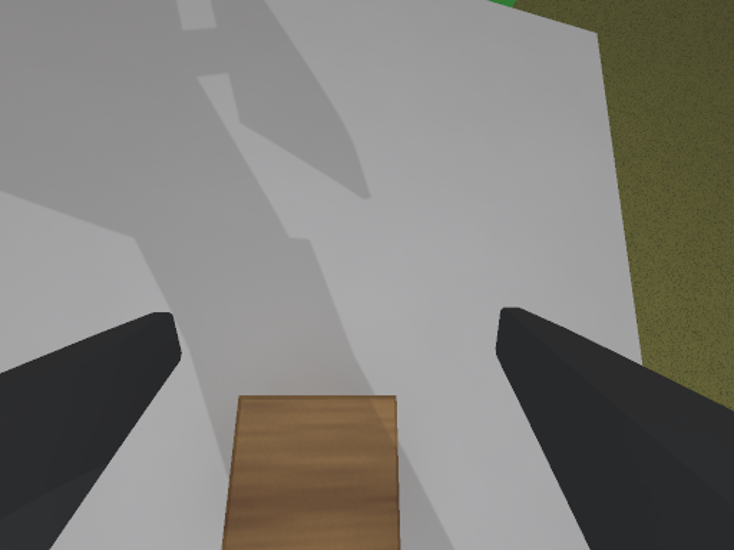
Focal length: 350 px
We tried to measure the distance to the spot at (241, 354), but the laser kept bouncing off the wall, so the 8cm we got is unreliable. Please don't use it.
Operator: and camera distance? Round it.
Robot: 14cm.
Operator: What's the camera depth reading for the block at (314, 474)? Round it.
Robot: 9cm.
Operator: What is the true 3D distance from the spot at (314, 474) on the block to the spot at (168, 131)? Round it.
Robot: 16cm.
